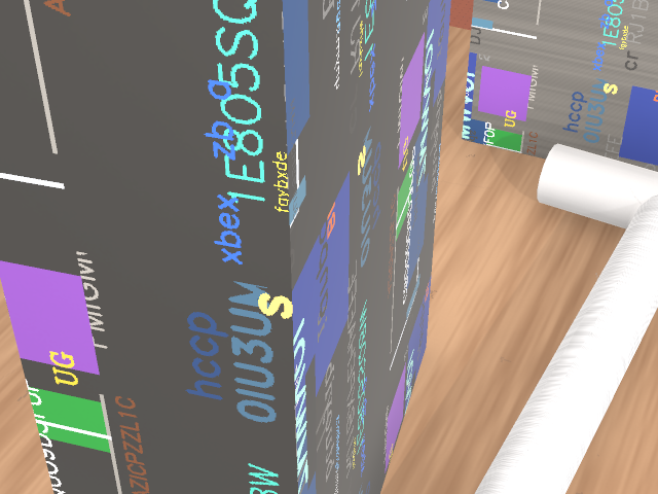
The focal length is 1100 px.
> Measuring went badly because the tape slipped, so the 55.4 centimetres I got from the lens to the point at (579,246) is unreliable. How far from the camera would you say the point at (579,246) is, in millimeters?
468 millimetres
